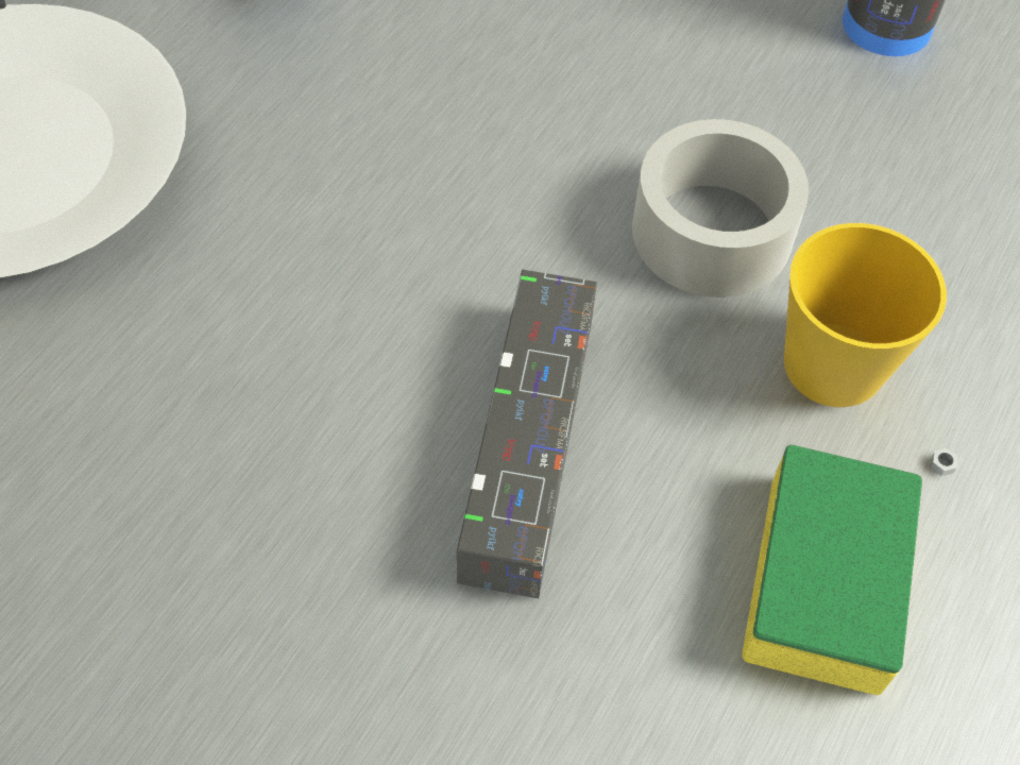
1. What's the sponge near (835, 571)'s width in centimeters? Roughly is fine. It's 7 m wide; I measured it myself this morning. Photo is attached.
7 m can't be right. It looks like about 7 centimetres.
